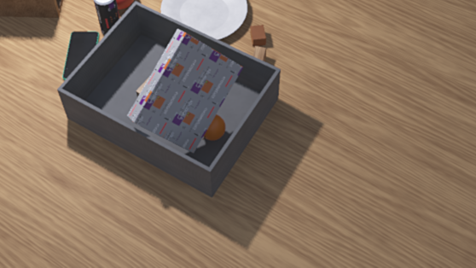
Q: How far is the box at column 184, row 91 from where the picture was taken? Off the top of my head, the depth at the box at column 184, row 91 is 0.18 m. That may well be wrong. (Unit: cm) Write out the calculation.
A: Real span ≈ 16.5 cm
Opposite edges: (152, 73), (217, 111)
Span in pixels = sqrt((217 - 152)^2 + (111 - 73)^2) = 75 px
Focal length ≈ 740 px
Depth = focal length * real span / span in pixels = 740 * 16.5 / 75 = 162.8 cm
